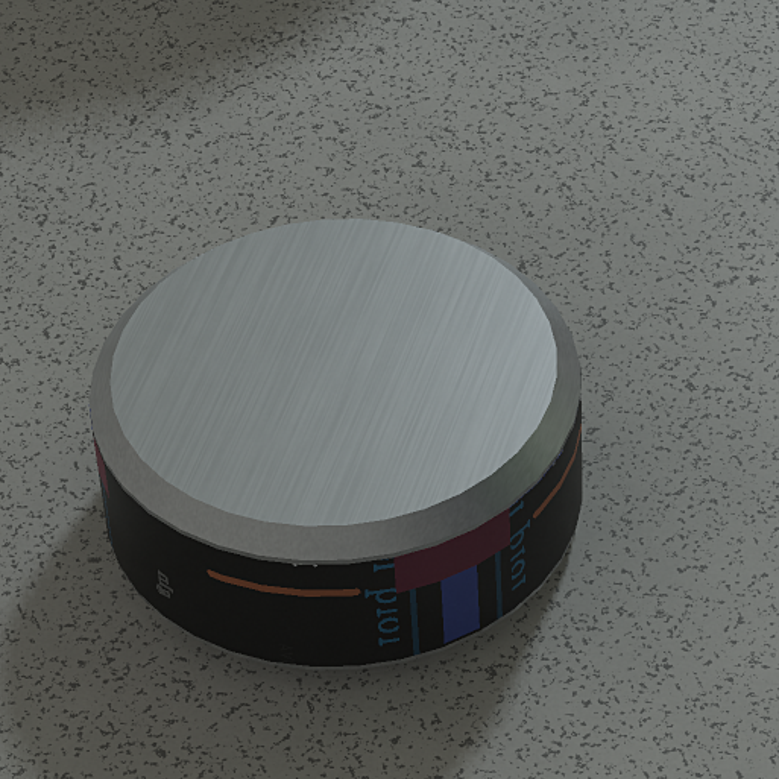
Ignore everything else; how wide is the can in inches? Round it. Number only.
3
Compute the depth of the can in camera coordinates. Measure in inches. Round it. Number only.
23
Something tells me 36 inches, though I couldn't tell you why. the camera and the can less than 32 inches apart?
yes
